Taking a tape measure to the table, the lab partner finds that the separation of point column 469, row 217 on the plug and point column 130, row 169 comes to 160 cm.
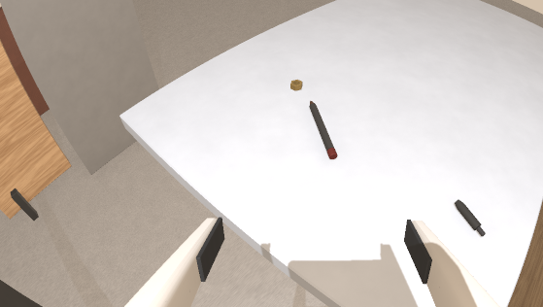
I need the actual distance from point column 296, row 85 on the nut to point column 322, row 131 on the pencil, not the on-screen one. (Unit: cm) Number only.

10.9

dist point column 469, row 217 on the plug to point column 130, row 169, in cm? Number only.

160

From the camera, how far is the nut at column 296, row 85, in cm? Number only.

47.2

